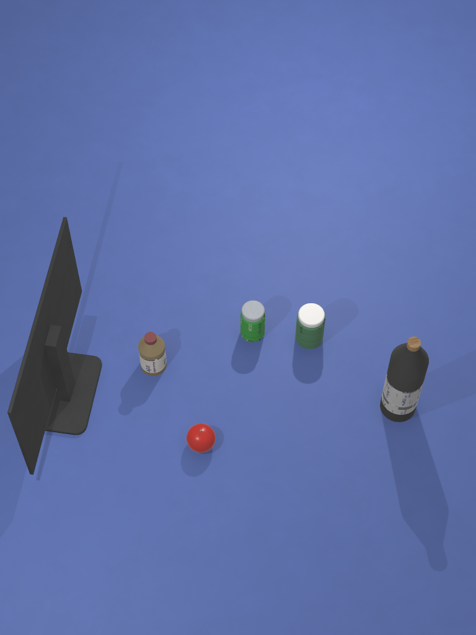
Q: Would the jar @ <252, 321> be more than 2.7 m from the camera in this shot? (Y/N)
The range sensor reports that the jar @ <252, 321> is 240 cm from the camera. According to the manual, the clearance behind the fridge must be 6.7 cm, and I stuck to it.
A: N
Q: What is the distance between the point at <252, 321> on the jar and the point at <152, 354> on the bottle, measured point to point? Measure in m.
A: 0.22 m
